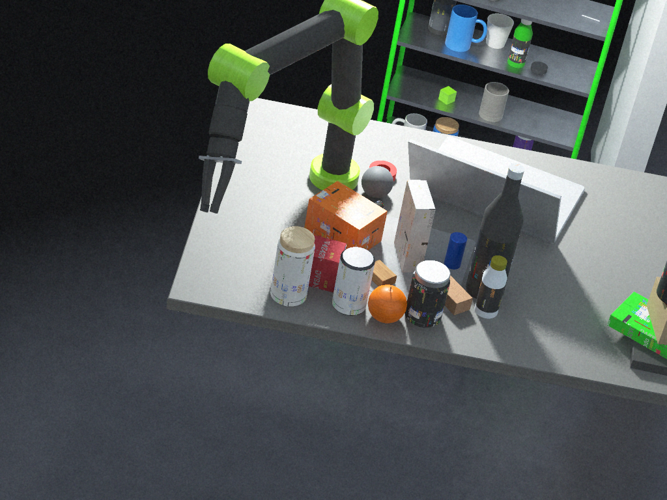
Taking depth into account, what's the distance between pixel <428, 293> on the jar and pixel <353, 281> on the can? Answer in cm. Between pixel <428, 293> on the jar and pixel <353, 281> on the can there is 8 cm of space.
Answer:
8 cm
